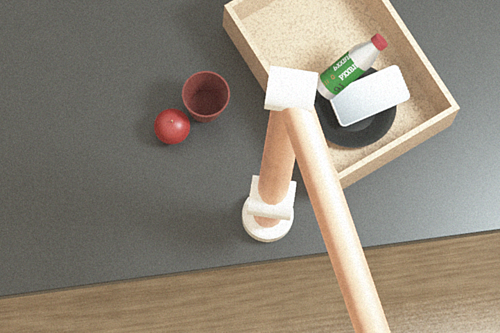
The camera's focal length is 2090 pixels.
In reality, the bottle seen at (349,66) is 0.05m wide.
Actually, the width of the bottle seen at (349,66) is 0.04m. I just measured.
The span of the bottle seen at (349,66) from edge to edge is 0.04m.
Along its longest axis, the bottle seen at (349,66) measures 0.13m.
